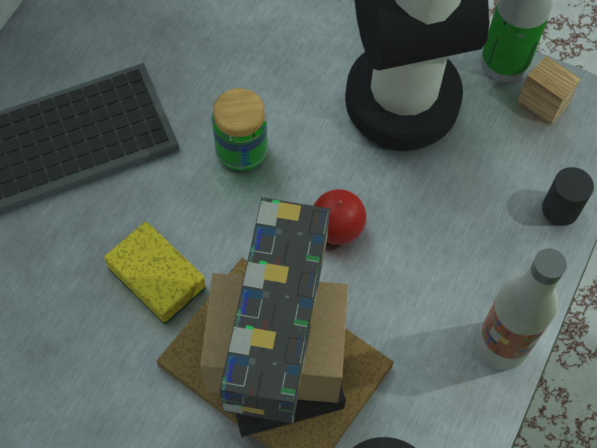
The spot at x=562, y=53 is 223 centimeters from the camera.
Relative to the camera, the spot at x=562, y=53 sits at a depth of 223 centimeters.
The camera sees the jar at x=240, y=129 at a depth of 117 centimeters.
